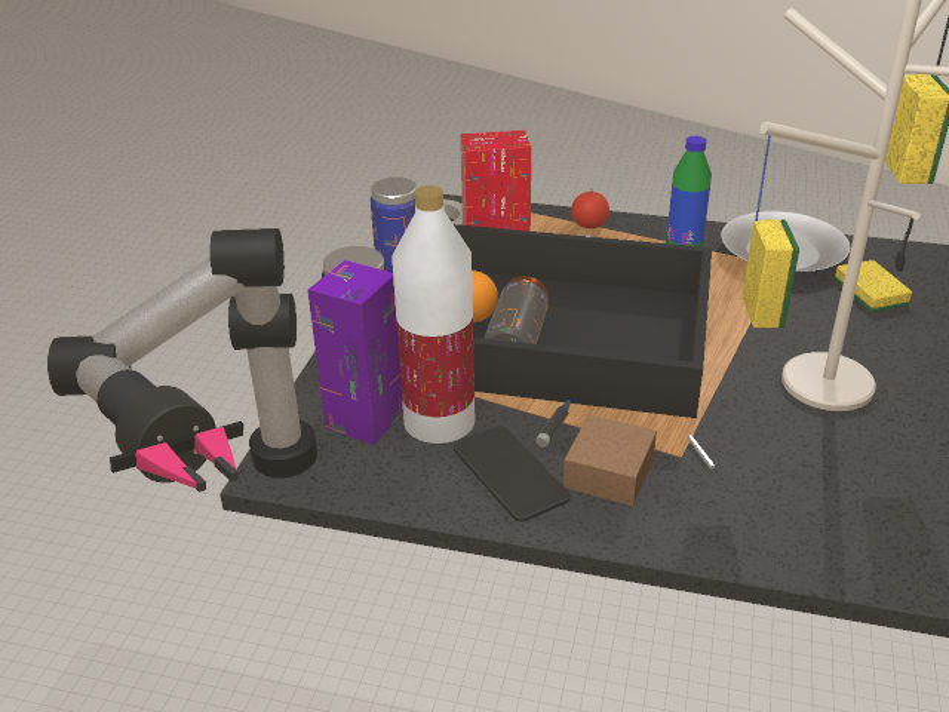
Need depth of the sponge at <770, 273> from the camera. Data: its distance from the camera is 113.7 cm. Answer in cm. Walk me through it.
Distance ≈ 113.7 cm (as stated)
Answer: 113.7 cm
